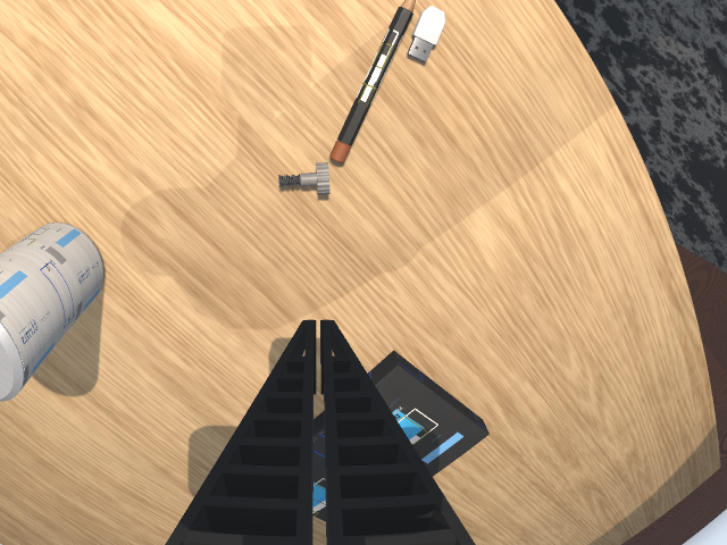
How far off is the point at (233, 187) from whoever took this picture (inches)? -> 10.5
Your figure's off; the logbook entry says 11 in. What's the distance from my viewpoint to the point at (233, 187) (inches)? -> 11
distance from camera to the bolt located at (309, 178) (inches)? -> 10.6
